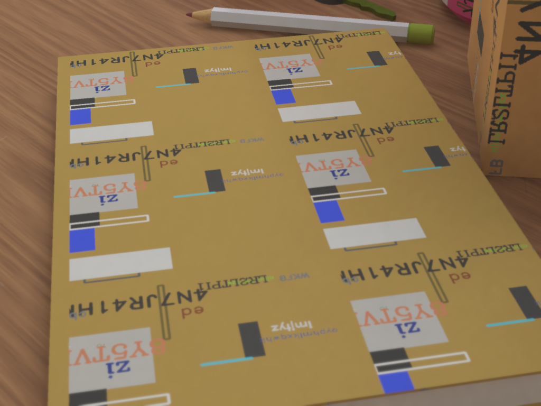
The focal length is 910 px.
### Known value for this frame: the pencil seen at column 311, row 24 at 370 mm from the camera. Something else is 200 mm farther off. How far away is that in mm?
570

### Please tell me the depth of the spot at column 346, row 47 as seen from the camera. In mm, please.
334

